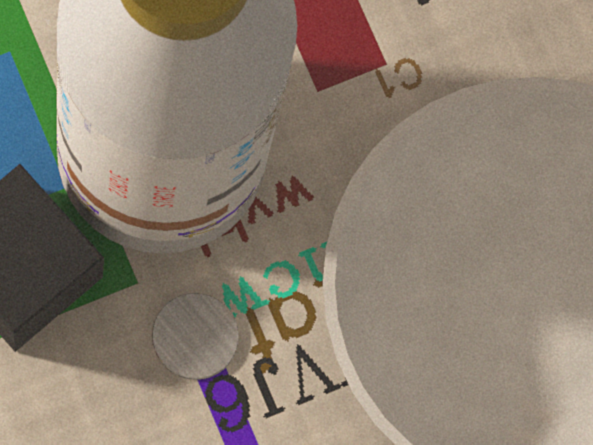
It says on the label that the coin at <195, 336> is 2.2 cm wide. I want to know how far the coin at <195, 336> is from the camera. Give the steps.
Physical span ~ 2.2 cm (your figure)
Endpoints: (152, 336), (238, 336)
Span in pixels = 238 - 152 = 86 px
Focal length ~ 3340 px
Distance = focal length * physical span / span in pixels = 3340 * 2.2 / 86 = 85.4 cm
